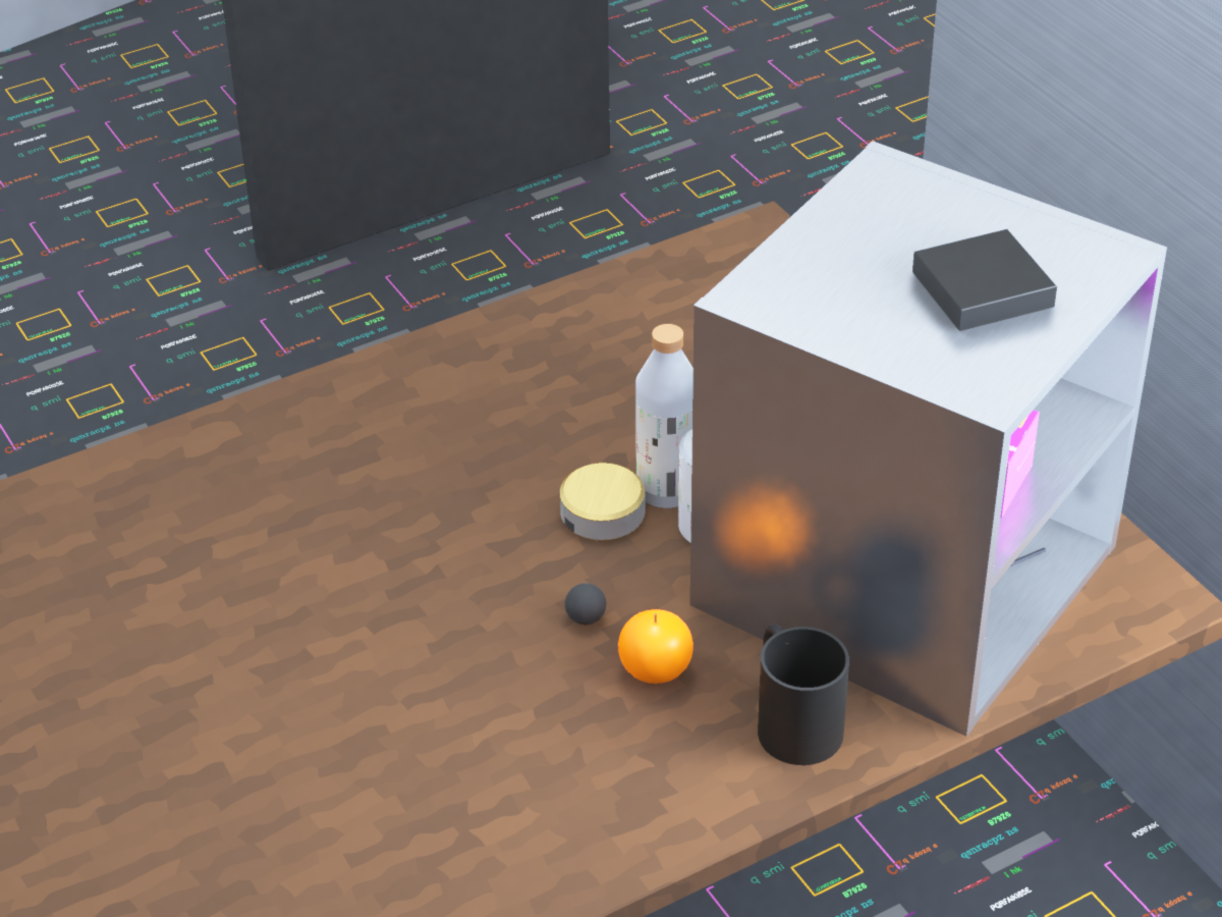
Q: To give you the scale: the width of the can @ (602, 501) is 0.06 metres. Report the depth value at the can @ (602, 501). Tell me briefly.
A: The depth is 1.74 metres.
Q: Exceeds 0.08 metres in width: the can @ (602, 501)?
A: no
